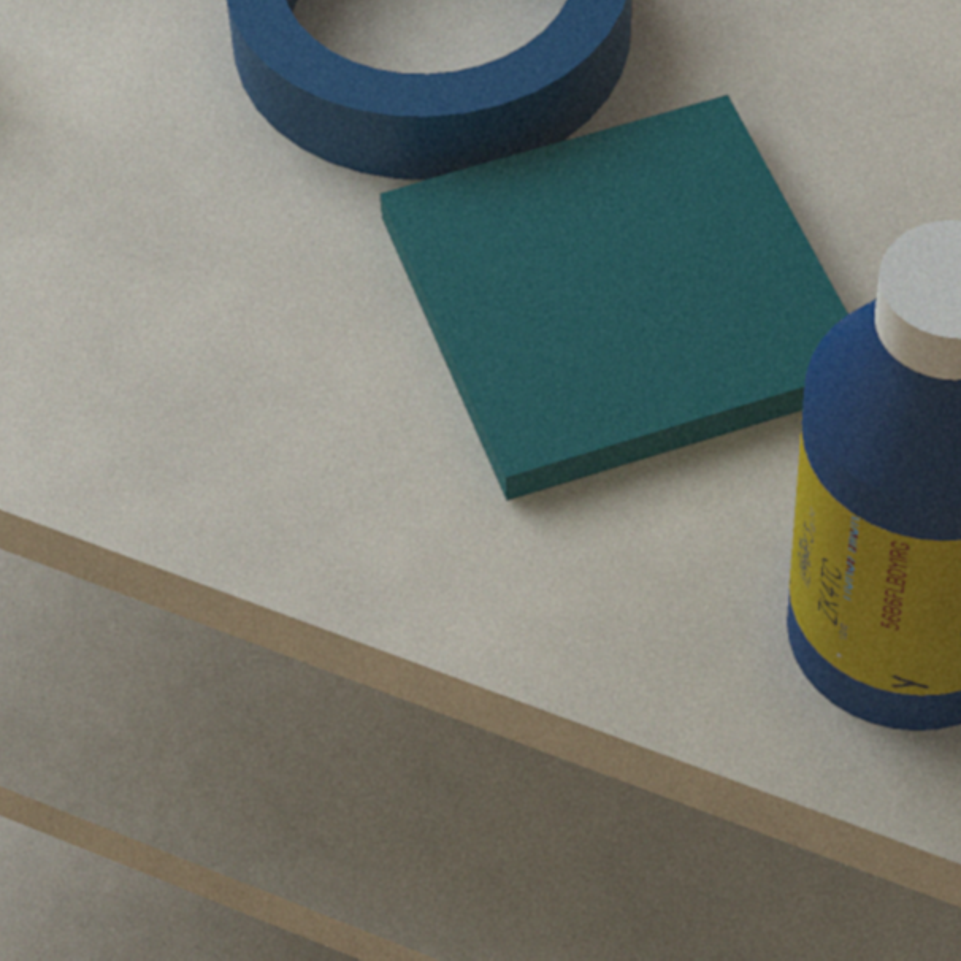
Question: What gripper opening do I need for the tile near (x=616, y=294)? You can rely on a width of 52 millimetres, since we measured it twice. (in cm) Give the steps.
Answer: True size = 5.2 cm (as stated)
Answer: 5.2 cm
